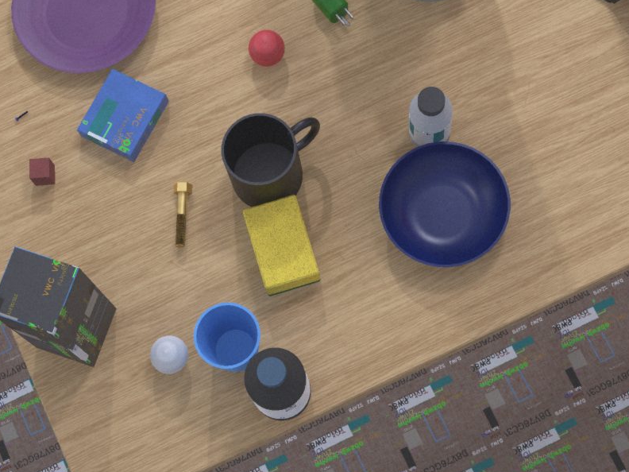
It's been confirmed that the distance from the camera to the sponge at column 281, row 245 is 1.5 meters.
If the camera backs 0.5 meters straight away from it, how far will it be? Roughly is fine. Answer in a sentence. It works out to 2 meters.
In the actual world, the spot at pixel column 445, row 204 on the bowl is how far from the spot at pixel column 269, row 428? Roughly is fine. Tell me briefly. 0.3 meters
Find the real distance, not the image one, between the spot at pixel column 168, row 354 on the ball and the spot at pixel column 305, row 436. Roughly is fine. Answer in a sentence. It comes to 0.9 meters.
